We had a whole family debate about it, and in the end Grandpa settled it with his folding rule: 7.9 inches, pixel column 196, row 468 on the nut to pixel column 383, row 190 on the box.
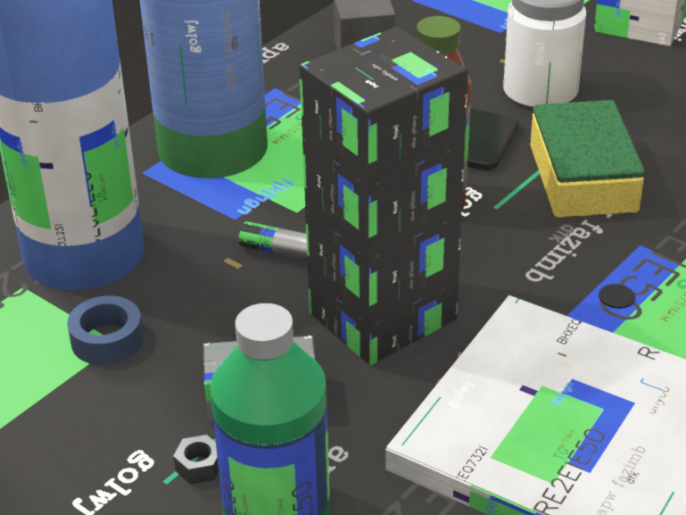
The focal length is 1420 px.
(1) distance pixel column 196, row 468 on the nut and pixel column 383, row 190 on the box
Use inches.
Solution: 7.9 inches.
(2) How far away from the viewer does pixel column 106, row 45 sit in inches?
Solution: 36 inches.
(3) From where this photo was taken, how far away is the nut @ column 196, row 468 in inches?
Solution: 33.5 inches.
